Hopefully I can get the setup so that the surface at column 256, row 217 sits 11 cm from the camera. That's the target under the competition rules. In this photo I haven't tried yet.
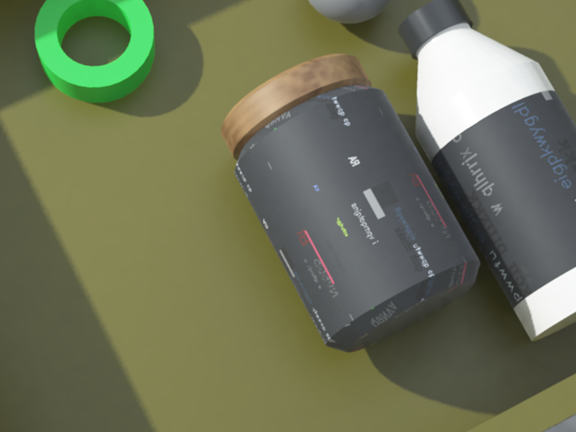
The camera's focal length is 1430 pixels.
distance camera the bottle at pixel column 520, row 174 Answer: 56.9 cm
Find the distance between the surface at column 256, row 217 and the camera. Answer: 61.9 cm
